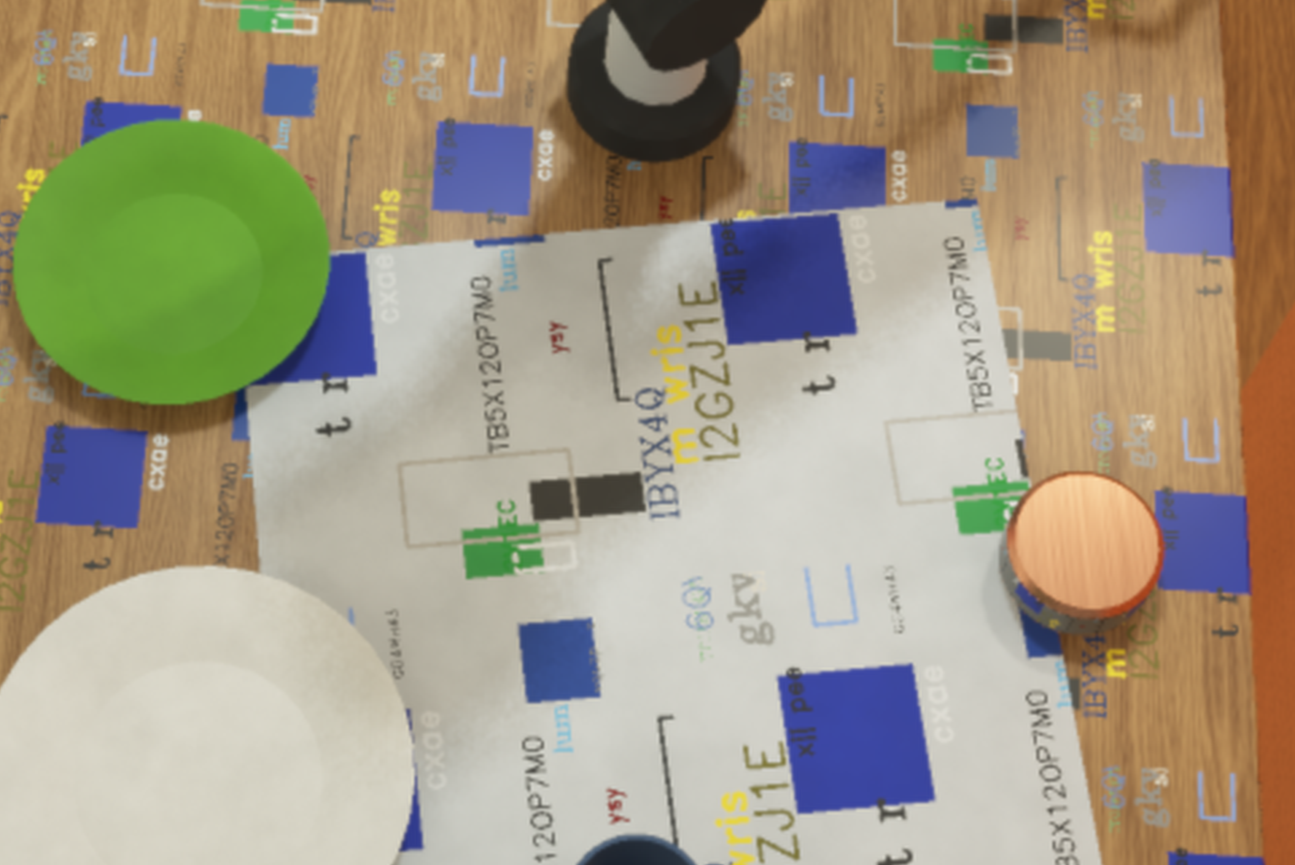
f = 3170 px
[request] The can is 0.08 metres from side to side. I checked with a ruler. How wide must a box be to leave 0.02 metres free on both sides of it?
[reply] Going by the figure you gave, it's 0.12 metres.
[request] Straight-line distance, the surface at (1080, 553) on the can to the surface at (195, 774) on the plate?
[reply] Straight line: 0.47 metres.
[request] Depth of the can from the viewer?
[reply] 1.63 metres.
